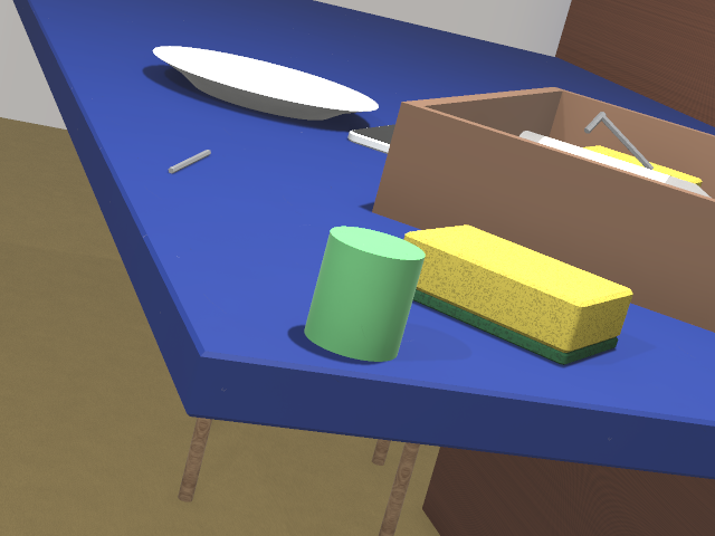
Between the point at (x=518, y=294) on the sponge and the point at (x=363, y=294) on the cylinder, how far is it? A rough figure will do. 12 cm
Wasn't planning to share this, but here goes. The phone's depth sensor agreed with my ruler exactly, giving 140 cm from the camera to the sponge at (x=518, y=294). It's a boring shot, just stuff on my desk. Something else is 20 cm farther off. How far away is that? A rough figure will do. 160 cm
